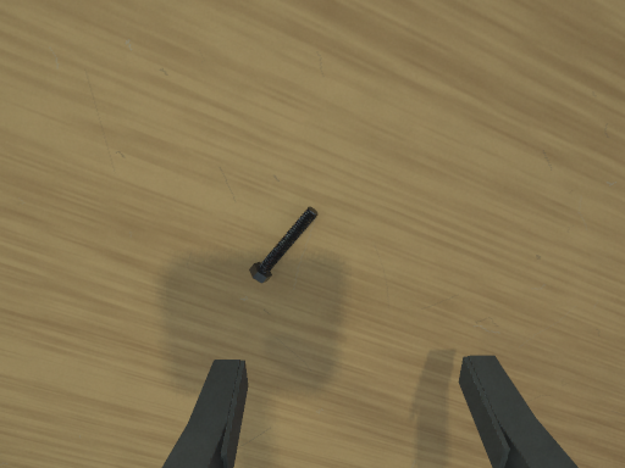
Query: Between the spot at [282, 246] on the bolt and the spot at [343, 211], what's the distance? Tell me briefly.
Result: ~2.2 centimeters
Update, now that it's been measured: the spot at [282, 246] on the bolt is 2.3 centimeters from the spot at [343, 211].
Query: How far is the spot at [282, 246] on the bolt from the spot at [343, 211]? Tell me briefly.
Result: I get 2.3 centimeters.
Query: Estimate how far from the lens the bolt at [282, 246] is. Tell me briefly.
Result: Depth: 13.8 centimeters.
